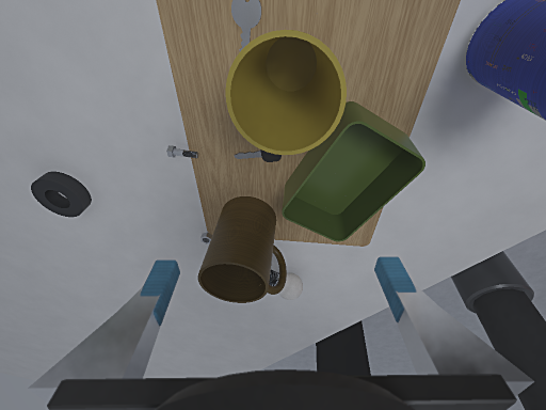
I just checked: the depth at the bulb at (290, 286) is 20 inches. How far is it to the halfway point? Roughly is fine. 10 inches.
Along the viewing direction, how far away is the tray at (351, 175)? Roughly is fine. 15 inches.
